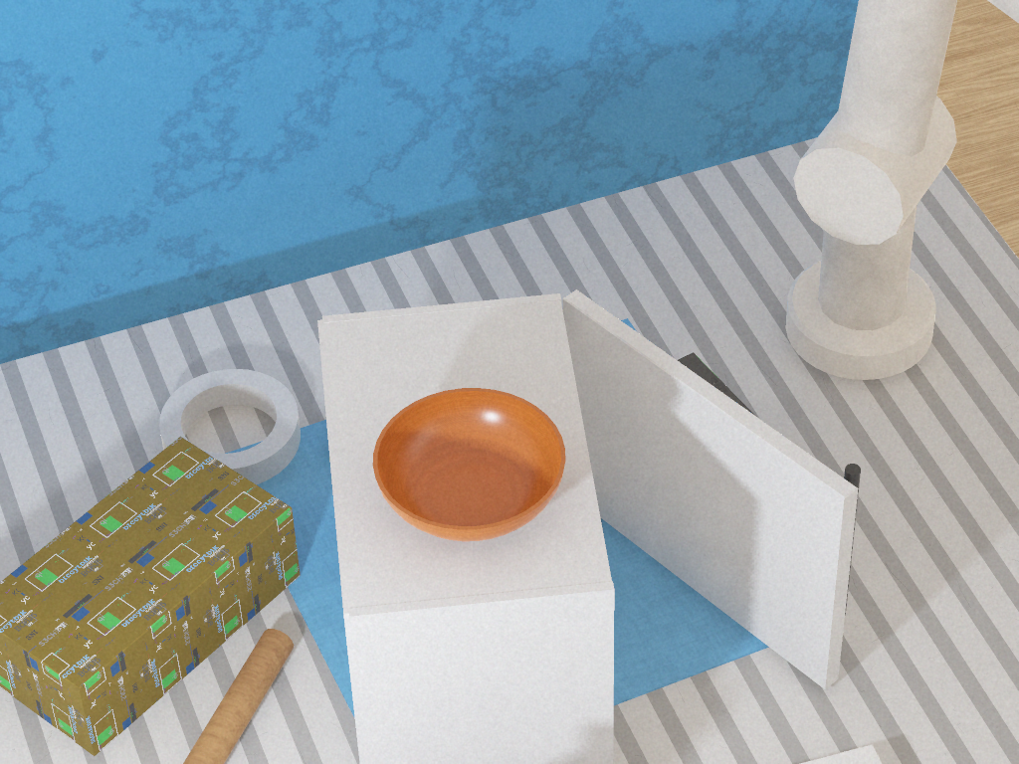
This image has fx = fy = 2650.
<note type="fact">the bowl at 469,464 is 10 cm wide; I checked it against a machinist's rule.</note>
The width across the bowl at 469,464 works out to 10 cm.
